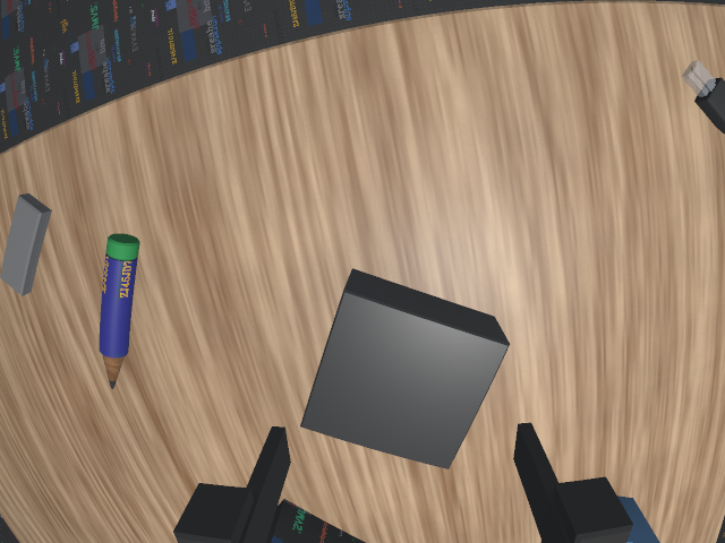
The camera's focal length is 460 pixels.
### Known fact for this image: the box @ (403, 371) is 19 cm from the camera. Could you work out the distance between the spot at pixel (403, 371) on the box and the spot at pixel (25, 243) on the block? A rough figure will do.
22 cm

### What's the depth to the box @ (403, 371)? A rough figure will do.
19 cm

